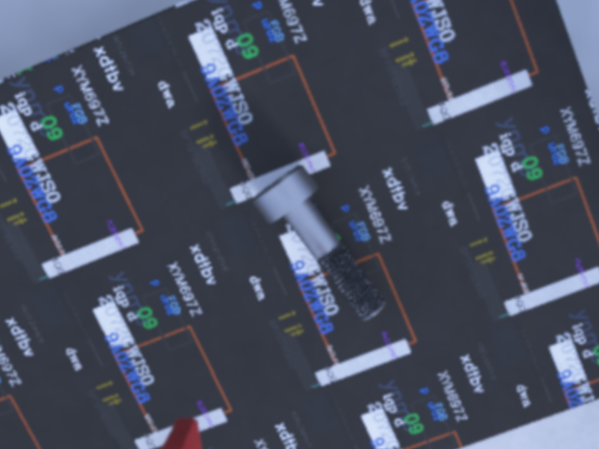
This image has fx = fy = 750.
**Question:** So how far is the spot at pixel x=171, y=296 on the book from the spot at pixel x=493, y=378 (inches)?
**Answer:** approx. 4 inches

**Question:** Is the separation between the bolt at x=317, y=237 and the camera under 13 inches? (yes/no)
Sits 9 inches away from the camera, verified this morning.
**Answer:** yes

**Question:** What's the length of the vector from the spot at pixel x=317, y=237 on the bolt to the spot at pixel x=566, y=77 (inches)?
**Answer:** approx. 4 inches

